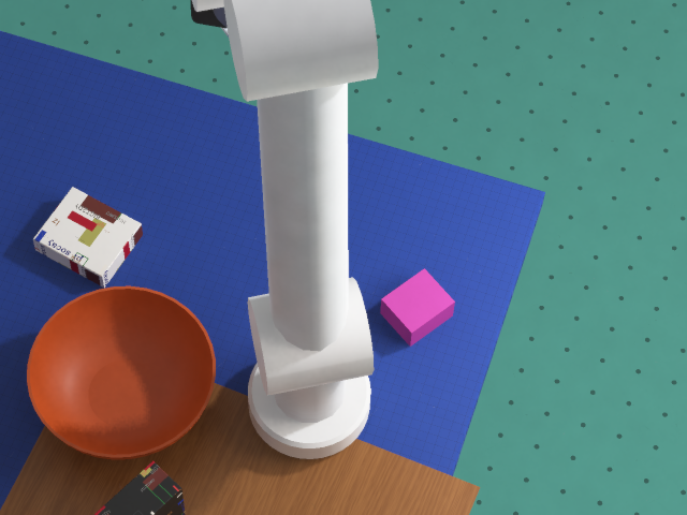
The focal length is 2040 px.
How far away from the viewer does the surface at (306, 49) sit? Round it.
1.5 m
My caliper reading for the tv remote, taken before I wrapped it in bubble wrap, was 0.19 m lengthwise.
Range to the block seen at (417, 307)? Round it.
2.1 m
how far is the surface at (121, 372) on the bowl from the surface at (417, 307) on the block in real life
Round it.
0.3 m
